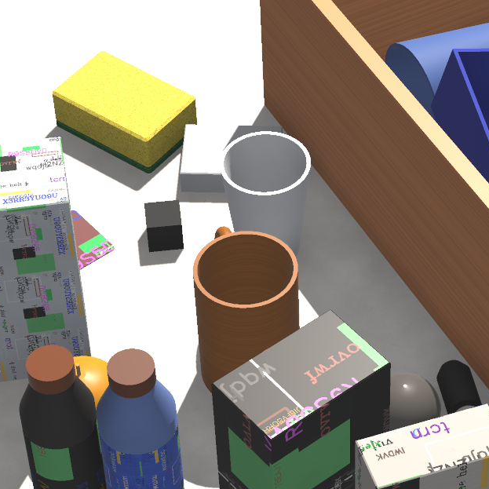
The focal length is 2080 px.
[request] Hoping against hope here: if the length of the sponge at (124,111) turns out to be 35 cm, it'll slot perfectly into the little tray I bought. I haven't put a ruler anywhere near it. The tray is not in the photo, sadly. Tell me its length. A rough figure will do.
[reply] 10 cm.
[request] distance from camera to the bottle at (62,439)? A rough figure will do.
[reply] 132 cm.
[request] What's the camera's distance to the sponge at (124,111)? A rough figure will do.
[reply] 161 cm.
